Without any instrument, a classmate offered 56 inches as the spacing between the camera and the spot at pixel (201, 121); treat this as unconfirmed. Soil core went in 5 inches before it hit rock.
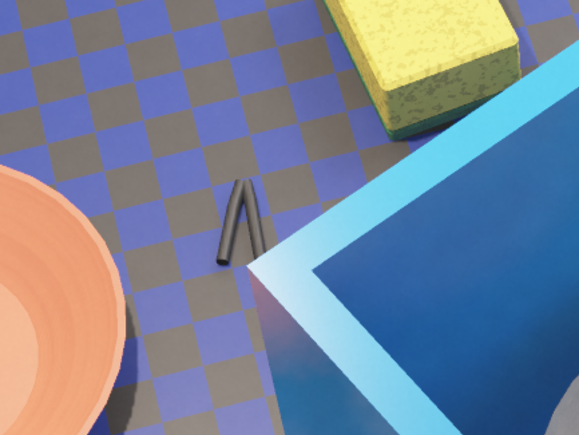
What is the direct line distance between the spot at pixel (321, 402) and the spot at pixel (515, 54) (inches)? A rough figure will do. About 11 inches
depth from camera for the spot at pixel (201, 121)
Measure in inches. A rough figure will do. About 48 inches
